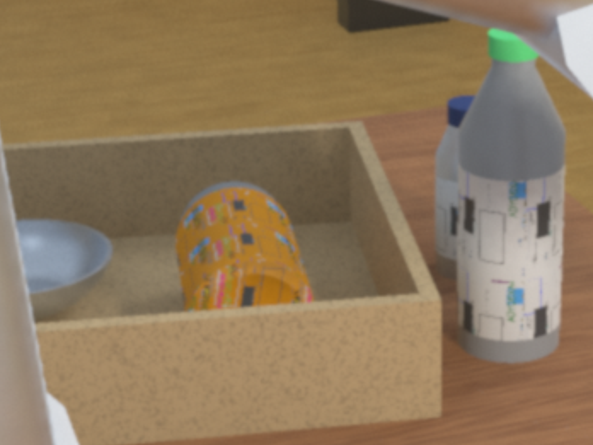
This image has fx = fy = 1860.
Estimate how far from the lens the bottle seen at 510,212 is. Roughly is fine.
110 centimeters

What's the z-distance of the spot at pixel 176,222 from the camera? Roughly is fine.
132 centimeters

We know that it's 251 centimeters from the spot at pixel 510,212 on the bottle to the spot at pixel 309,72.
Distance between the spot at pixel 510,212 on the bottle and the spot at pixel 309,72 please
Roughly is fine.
251 centimeters

